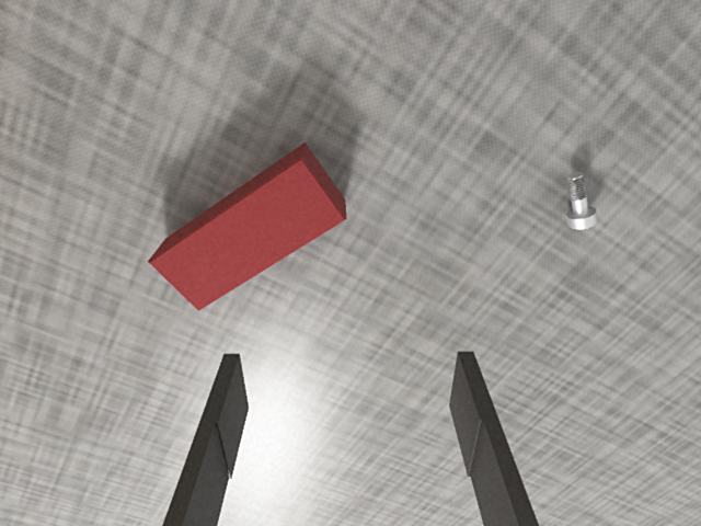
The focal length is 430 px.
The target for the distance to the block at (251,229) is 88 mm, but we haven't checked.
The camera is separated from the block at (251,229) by 218 mm.
